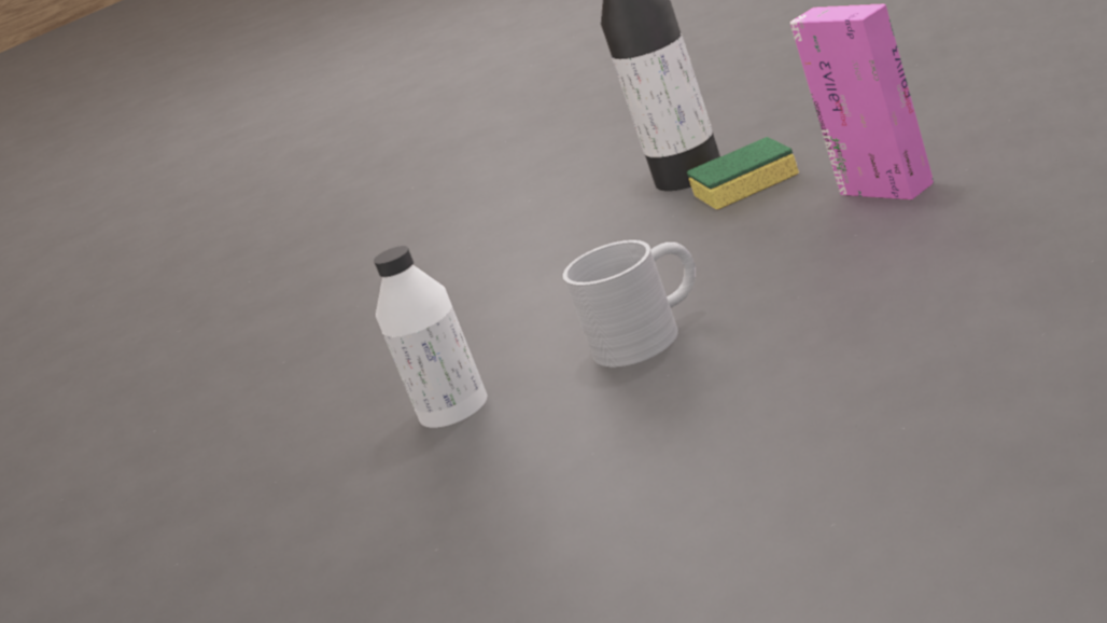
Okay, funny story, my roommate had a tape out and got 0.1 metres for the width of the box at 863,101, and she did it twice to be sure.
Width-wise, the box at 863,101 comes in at 0.1 metres.
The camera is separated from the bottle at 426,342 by 1.4 metres.
